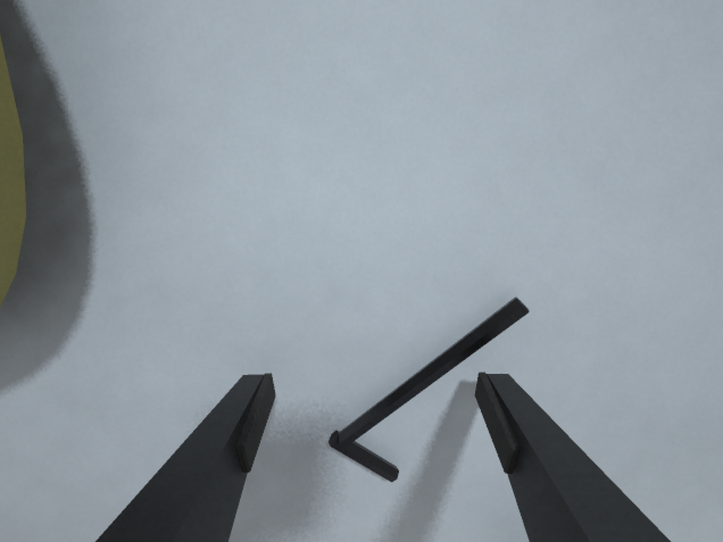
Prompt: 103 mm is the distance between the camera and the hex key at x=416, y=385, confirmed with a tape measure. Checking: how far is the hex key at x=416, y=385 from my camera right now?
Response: 103 mm.

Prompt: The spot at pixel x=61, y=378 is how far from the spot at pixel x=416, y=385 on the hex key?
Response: 120 mm.

